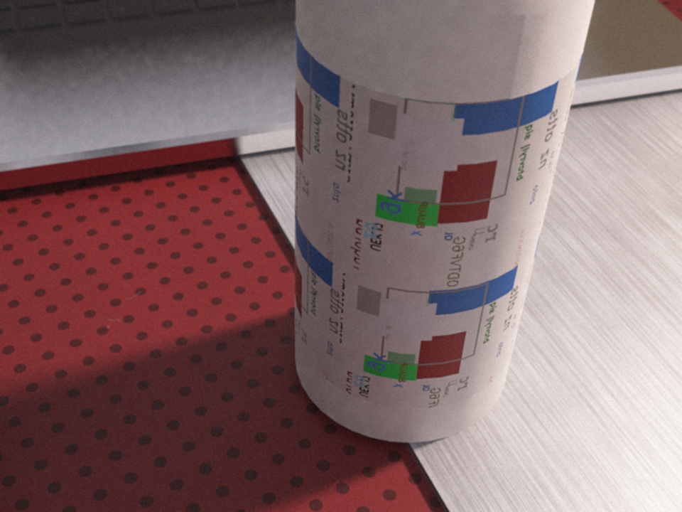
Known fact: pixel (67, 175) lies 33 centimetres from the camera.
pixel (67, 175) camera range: 33 centimetres
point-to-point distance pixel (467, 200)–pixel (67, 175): 18.2 centimetres
